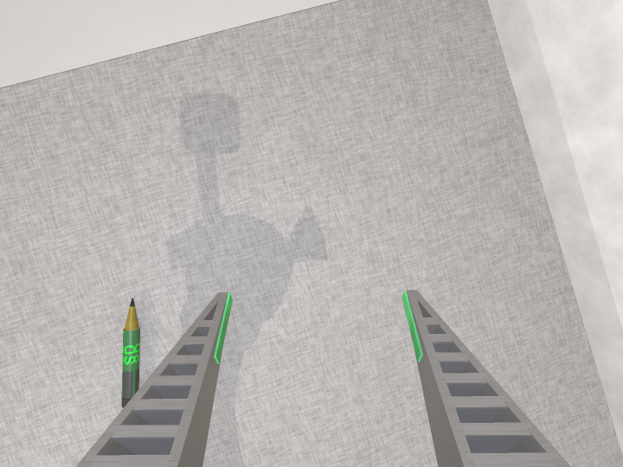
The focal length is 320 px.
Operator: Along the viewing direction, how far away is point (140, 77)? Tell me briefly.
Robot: 0.298 m from the camera.
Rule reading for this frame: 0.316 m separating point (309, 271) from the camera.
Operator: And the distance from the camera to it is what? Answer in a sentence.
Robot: The depth is 0.316 m.
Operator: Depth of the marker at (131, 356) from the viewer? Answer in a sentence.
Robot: It's 0.286 m away.
